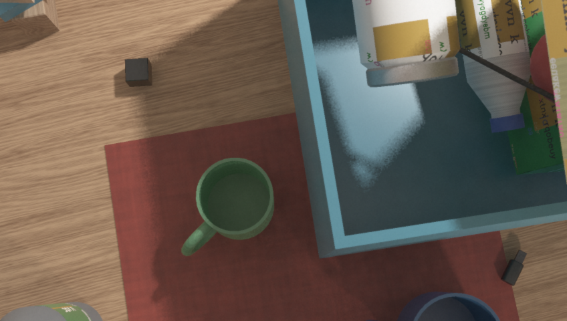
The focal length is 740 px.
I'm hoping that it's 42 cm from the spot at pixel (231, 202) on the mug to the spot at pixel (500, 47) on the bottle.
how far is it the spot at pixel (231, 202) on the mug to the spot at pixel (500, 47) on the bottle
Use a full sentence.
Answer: The segment joining the spot at pixel (231, 202) on the mug and the spot at pixel (500, 47) on the bottle has a length of 29.7 cm.
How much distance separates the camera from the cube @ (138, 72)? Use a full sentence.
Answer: The range from the camera to the cube @ (138, 72) is 75 cm.
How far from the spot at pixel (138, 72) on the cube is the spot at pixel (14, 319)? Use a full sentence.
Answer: A string stretched from the spot at pixel (138, 72) on the cube to the spot at pixel (14, 319) would measure 28.2 cm.
